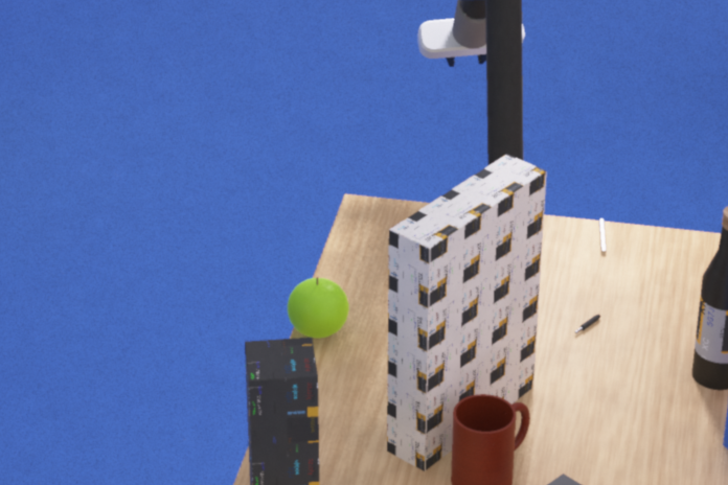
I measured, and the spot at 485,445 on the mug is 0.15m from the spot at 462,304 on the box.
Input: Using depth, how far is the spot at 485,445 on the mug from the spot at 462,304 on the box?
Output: 0.15m
